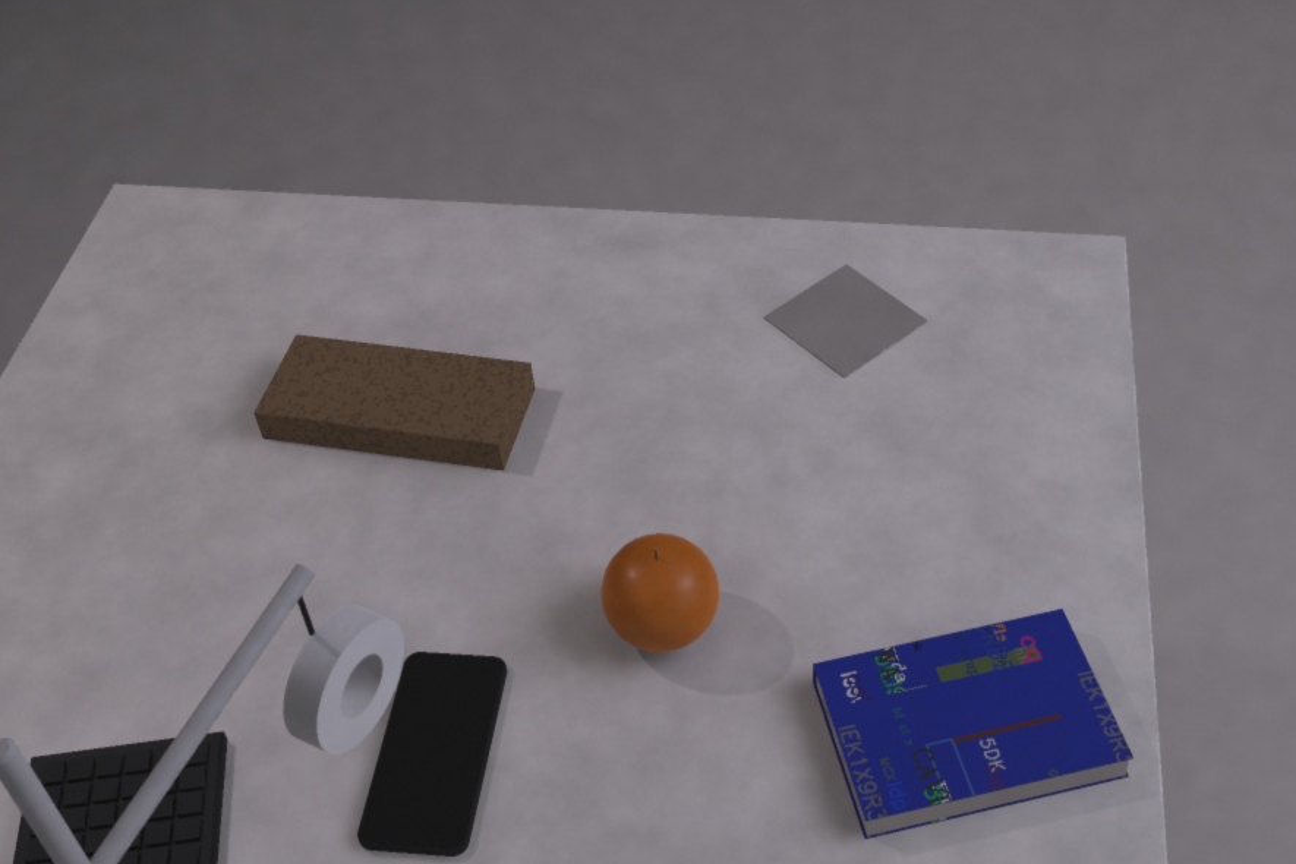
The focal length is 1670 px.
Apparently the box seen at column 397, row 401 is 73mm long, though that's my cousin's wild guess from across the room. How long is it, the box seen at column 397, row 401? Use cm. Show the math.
Distance ≈ 133.2 cm
Endpoints: (269, 385), (523, 417)
Apparent size = sqrt((523 - 269)^2 + (417 - 385)^2) = 256 px
True size = distance * apparent size / focal length = 133.2 * 256 / 1670 = 20.4 cm
